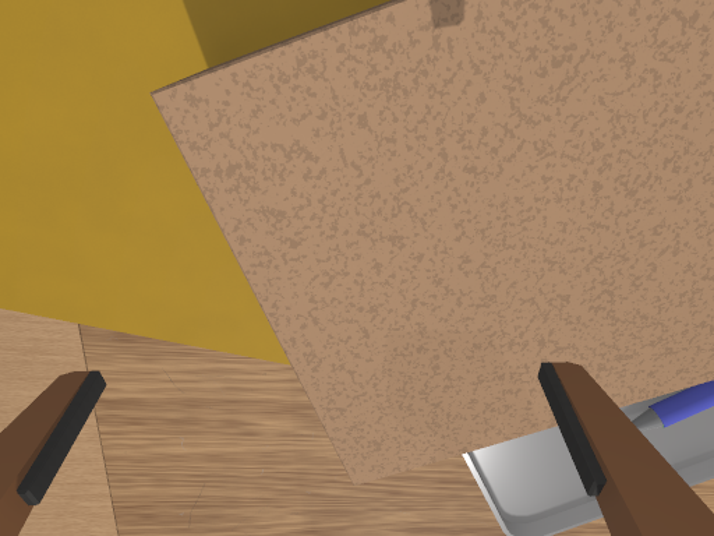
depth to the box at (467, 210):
154mm
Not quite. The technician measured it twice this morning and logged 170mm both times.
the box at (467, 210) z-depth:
170mm
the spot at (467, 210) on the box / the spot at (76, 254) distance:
225mm
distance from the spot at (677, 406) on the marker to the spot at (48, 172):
448mm
